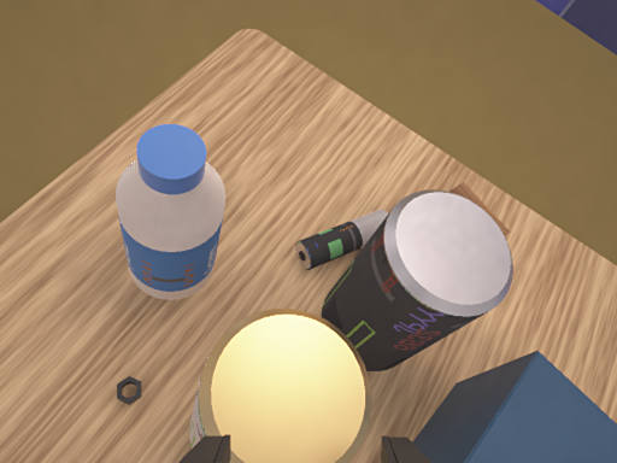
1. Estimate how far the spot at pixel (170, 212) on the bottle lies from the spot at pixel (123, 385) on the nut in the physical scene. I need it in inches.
4.4
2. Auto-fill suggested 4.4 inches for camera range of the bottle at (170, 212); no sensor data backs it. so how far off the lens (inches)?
9.2
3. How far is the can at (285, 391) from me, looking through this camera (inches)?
7.2
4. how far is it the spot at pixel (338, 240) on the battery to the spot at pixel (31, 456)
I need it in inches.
8.4
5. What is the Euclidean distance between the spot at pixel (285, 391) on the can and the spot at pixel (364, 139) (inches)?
10.7
